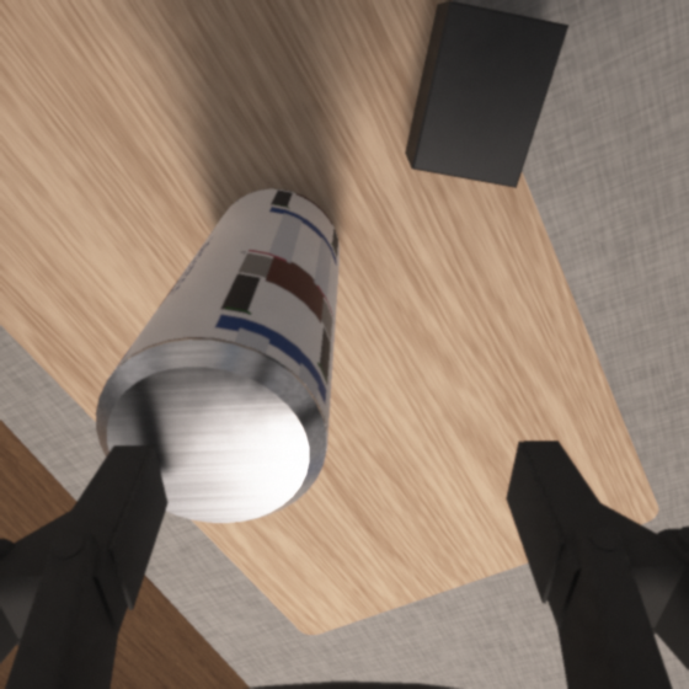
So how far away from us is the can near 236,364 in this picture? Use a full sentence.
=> The can near 236,364 is at a depth of 11.5 cm.
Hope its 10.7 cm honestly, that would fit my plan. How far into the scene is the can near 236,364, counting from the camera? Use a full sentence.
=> Measured from the camera, the can near 236,364 is 11.5 cm away.
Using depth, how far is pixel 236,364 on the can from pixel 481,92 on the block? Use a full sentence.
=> In the real scene, pixel 236,364 on the can and pixel 481,92 on the block are separated by 12.8 cm, point to point.
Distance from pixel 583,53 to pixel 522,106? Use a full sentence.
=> Measured point to point, pixel 522,106 and pixel 583,53 are 4.5 cm apart.
